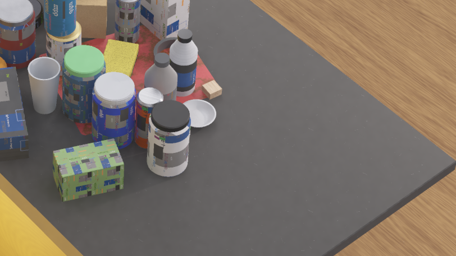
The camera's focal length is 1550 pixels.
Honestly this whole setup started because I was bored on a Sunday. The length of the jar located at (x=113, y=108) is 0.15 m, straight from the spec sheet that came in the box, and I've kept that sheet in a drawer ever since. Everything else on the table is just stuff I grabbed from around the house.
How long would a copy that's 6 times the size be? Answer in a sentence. That comes to 0.9 m.
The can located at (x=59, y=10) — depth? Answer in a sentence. The range from the camera to the can located at (x=59, y=10) is 3.57 m.
